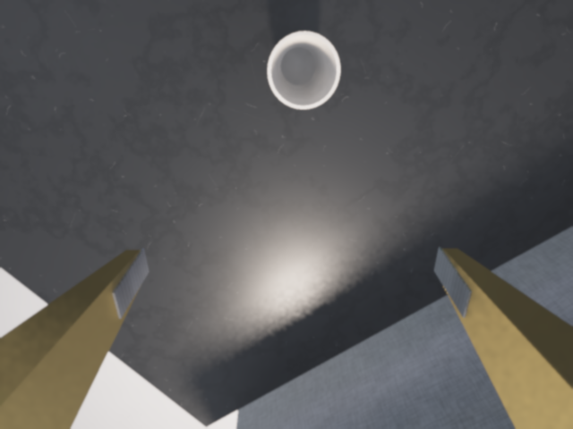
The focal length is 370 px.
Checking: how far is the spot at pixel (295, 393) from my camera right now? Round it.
About 76 cm.
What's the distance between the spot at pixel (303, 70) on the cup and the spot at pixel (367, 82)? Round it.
About 8 cm.
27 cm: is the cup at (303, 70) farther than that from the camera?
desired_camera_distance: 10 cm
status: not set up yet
Yes.
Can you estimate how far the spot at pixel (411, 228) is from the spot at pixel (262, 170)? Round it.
About 23 cm.
